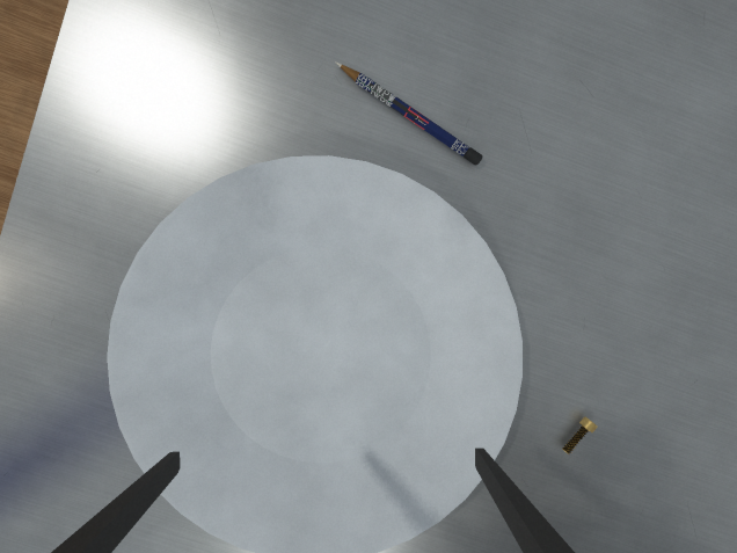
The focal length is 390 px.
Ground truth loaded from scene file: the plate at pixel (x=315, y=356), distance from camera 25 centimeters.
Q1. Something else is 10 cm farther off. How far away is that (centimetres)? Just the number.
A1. 35

